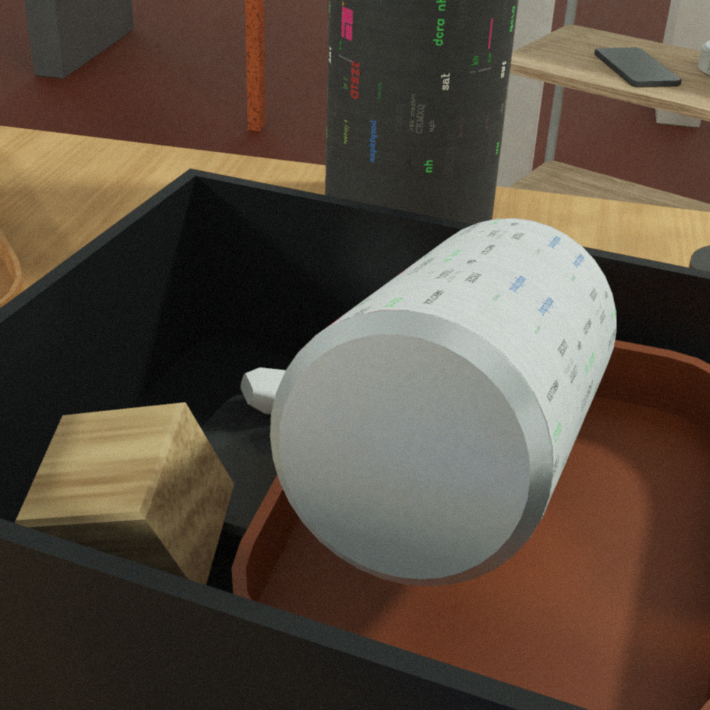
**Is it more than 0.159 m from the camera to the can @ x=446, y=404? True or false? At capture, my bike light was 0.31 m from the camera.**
true

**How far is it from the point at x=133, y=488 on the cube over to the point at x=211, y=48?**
Somewhere around 3.563 m.

